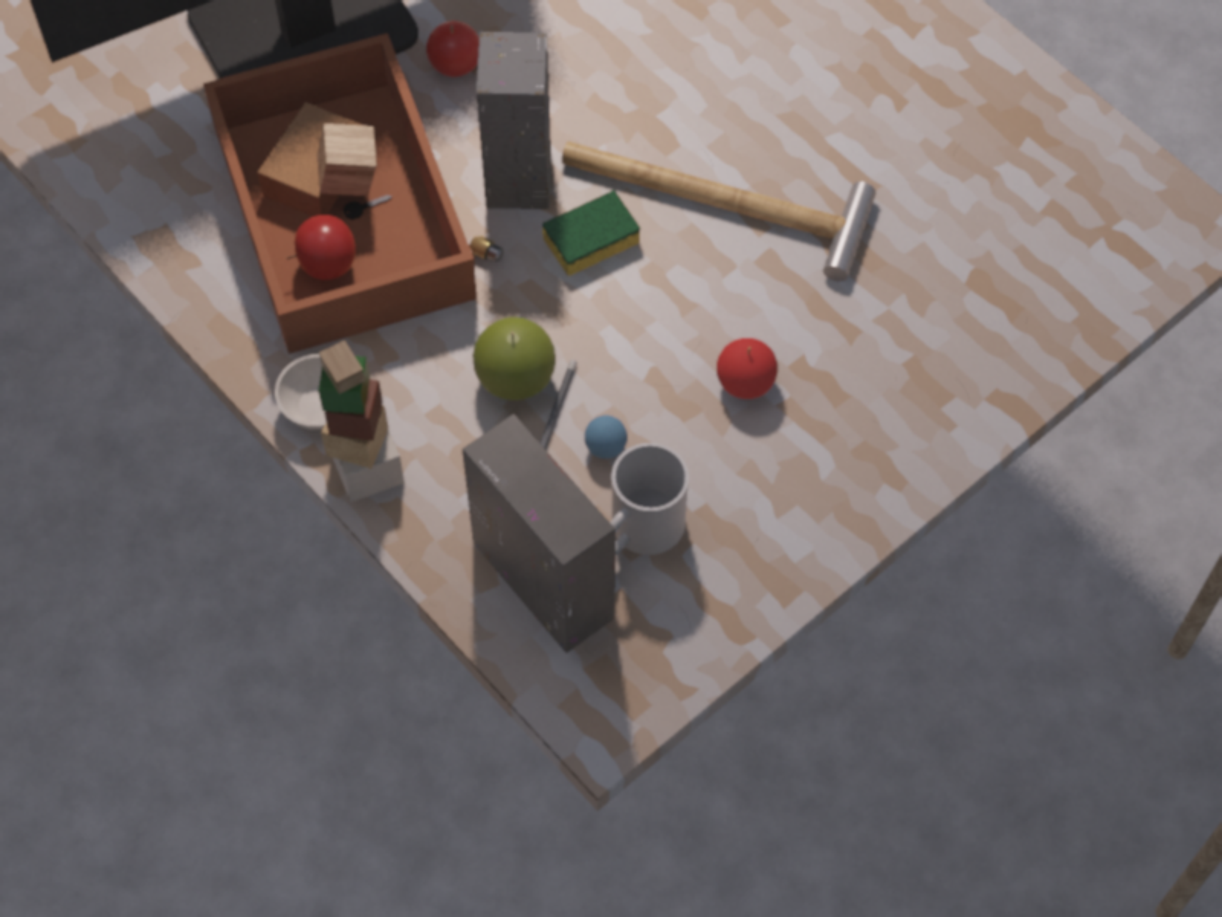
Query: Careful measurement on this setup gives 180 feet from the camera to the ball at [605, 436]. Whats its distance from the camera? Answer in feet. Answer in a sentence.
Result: About 6.9 feet, going by the photo. Is 180 feet a typo?
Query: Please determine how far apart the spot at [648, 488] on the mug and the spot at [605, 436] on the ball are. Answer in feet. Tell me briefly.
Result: Just about 0.2 feet.
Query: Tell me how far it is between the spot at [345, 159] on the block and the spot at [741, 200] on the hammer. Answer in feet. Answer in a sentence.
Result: My estimate is 1.3 feet.
